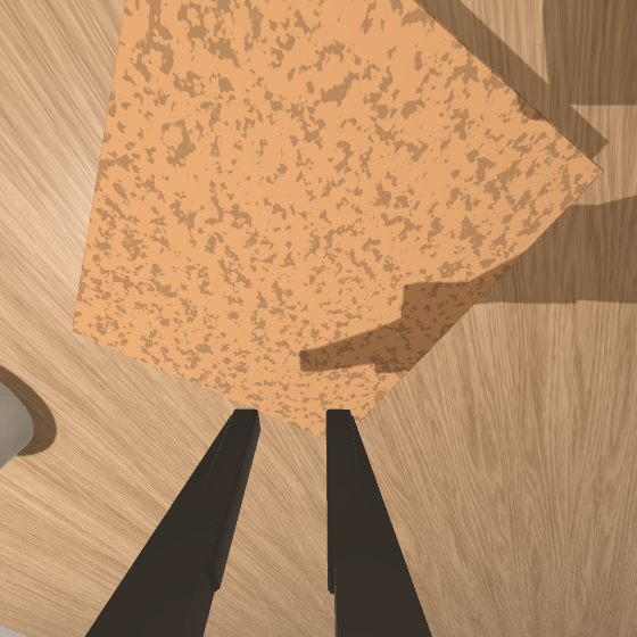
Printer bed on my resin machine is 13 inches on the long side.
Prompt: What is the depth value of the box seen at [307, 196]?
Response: The distance from the camera to the box seen at [307, 196] is 3.1 inches.

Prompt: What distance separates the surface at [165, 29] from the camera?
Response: The range from the camera to the surface at [165, 29] is 2.5 inches.

